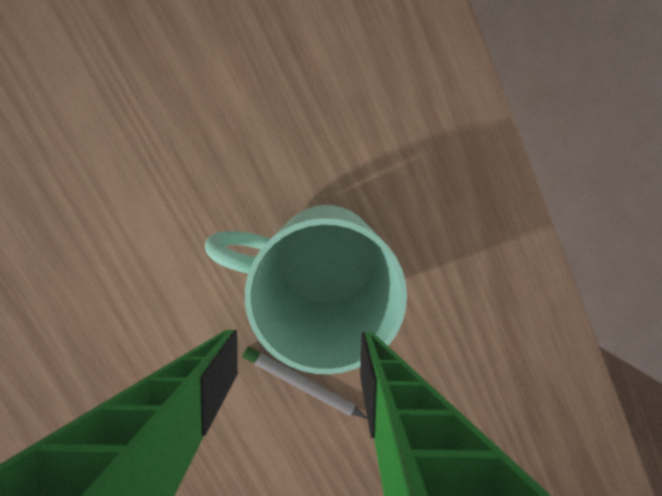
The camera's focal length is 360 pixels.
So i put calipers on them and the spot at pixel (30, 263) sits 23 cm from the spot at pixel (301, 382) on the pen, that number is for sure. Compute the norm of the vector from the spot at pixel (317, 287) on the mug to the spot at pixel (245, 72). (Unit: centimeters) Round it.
approx. 17 cm
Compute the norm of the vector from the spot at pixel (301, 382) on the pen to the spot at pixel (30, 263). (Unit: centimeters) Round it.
23 cm
